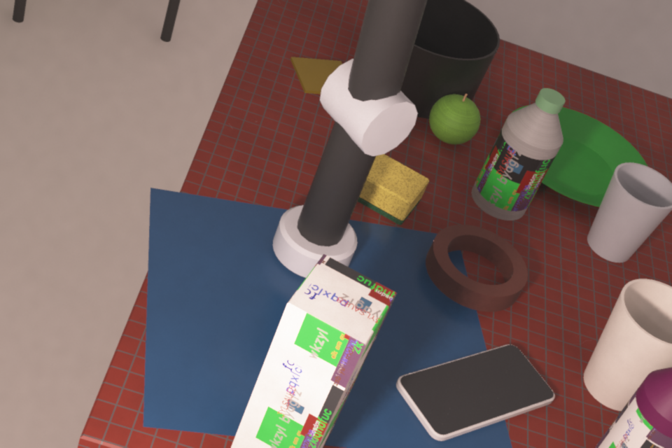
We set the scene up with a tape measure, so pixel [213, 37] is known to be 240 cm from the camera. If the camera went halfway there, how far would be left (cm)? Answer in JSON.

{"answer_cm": 120}

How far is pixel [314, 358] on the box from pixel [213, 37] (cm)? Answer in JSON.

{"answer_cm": 182}

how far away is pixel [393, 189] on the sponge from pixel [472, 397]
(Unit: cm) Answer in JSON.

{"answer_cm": 21}

